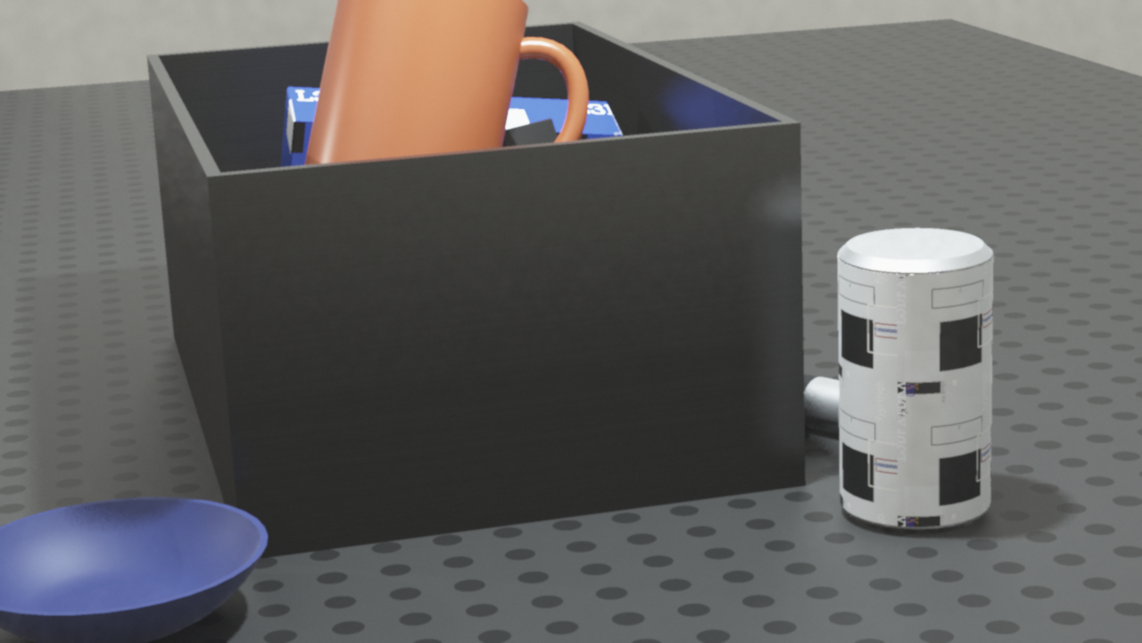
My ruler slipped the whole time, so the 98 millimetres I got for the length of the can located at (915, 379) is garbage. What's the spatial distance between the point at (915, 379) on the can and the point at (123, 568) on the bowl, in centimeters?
34.5 cm
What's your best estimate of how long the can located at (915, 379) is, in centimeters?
13.2 cm
